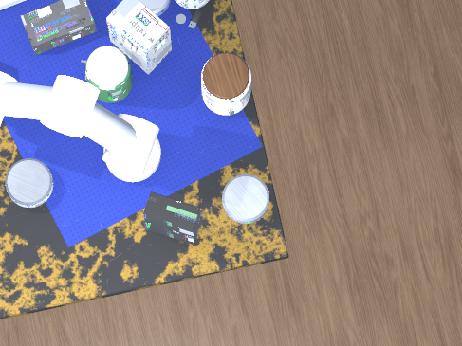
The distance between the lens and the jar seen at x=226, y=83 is 4.4 m.
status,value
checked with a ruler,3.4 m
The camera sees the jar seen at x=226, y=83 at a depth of 3.4 m.
